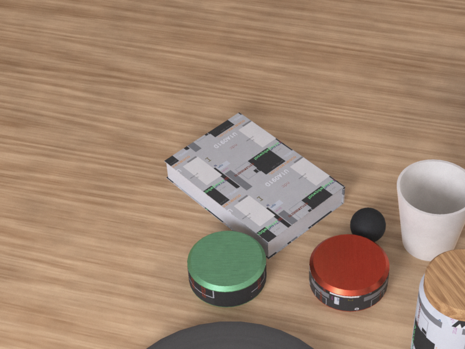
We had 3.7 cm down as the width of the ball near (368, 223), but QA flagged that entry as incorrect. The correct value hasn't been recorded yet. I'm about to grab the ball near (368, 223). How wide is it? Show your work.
Distance from the camera ≈ 113.0 cm
Edges: (352, 217), (385, 229)
Apparent size = √((385 − 352)² + (229 − 217)²) = 35 px
Focal length ≈ 1020 px
Actual size = distance from the camera × apparent size / focal length = 113.0 × 35 / 1020 = 3.9 cm
